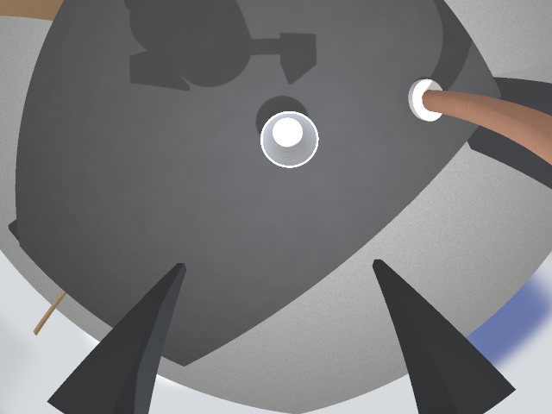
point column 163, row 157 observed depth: 44.2cm
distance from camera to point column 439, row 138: 41cm
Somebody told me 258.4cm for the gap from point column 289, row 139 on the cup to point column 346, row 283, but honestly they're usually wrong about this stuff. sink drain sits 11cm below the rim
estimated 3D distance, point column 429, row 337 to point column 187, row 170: 48cm
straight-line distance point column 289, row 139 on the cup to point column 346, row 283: 163.1cm
